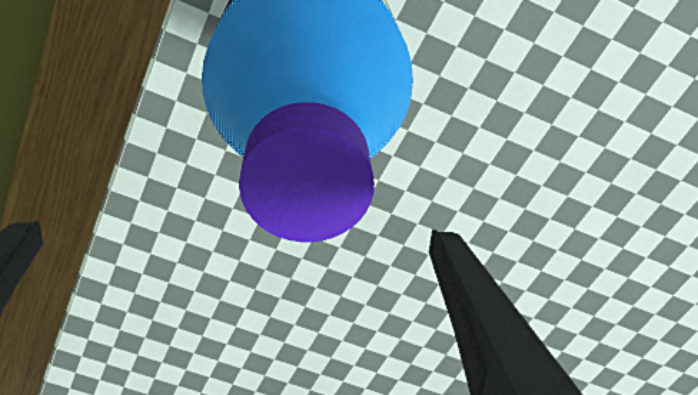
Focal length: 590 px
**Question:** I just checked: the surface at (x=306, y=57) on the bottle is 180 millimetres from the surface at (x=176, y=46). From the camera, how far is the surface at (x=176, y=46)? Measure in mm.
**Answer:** 300

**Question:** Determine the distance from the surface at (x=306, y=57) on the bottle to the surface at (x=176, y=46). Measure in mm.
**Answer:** 180

